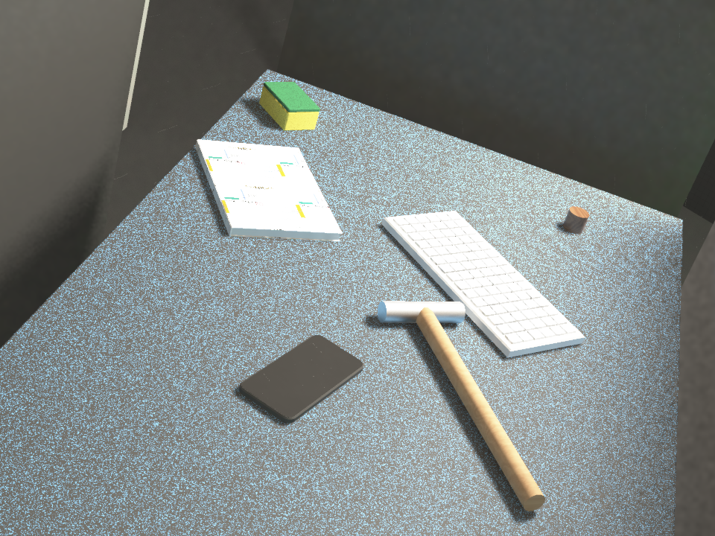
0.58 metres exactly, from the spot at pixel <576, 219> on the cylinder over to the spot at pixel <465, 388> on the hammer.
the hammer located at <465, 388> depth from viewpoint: 1.52 metres
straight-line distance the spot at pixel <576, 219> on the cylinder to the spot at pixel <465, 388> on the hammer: 0.58 metres
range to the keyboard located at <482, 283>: 1.76 metres
